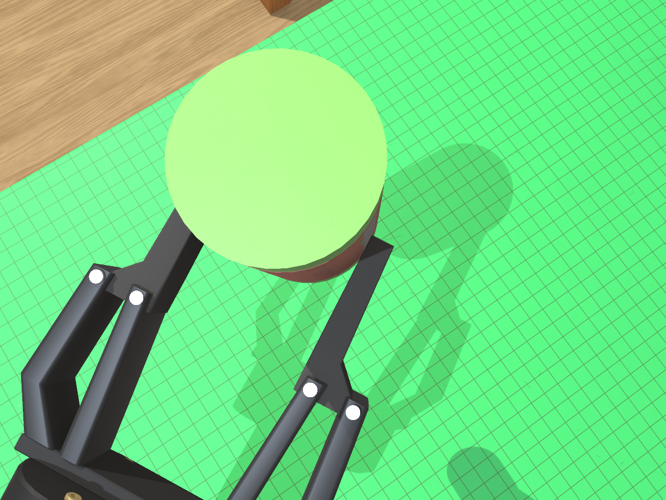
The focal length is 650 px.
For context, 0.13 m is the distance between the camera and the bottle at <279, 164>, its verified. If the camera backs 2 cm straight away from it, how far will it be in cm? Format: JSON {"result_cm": 15}
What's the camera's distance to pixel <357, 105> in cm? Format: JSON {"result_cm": 13}
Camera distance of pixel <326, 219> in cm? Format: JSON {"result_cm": 12.9}
